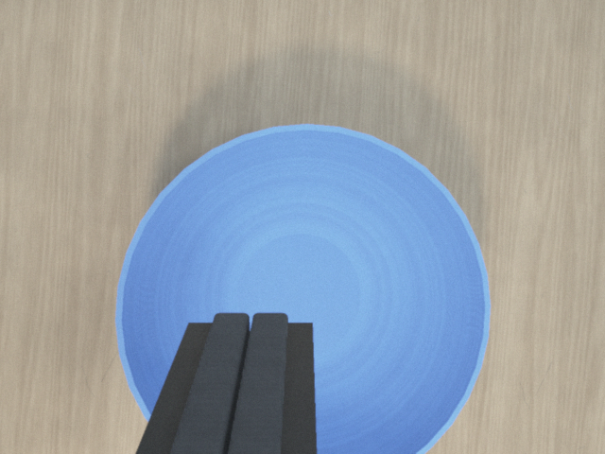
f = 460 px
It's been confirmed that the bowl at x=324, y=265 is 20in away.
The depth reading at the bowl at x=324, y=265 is 20in.
